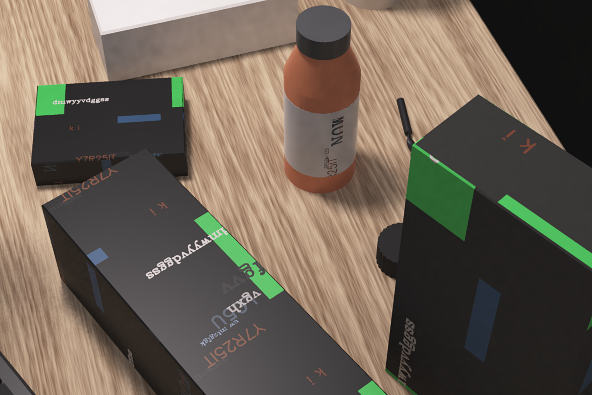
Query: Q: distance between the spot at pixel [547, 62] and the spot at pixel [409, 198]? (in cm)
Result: Approximately 93.3 cm
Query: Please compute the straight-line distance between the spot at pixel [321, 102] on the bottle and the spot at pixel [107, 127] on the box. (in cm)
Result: Approximately 14.6 cm
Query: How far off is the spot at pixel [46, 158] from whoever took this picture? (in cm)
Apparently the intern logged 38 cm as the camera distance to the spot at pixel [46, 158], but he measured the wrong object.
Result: Approximately 67.5 cm
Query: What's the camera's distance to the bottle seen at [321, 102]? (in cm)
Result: Approximately 62.6 cm
